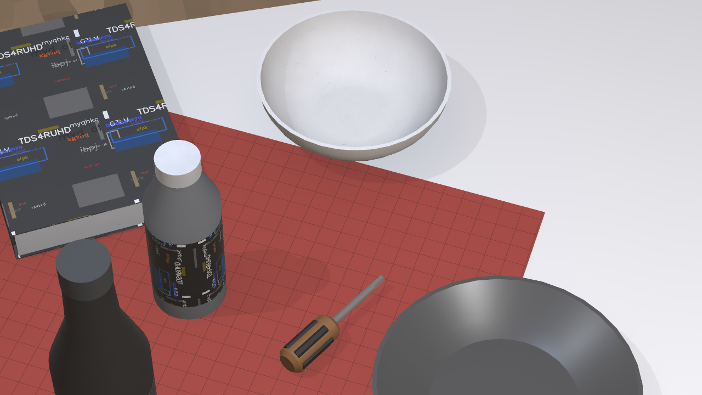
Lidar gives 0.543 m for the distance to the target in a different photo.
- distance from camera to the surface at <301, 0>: 2.268 m
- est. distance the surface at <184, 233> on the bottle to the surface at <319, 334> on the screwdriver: 0.12 m
